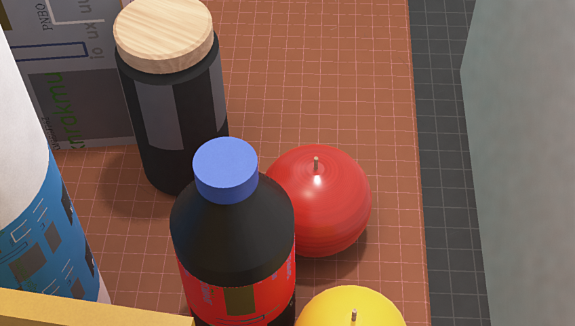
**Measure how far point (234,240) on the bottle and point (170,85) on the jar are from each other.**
Approx. 12 centimeters

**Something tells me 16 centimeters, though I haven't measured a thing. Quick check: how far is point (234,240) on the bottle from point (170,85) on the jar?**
Approx. 12 centimeters

